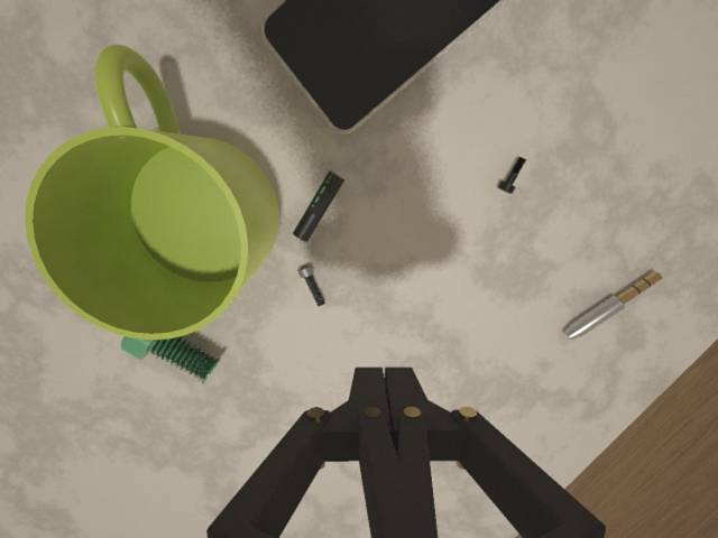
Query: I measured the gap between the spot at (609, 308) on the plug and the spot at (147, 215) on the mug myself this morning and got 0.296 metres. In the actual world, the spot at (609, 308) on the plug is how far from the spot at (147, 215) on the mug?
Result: 0.296 metres
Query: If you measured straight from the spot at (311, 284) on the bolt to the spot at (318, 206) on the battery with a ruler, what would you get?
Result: 0.049 metres
